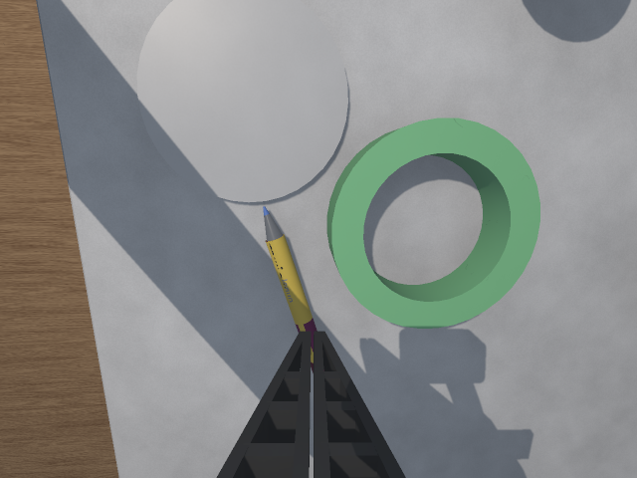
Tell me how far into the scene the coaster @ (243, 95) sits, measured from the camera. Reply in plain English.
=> Around 153 mm.
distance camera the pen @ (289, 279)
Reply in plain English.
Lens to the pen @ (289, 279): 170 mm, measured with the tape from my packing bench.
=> You said it's 170 mm.
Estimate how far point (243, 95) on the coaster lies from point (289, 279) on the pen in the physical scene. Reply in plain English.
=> I get 97 mm.
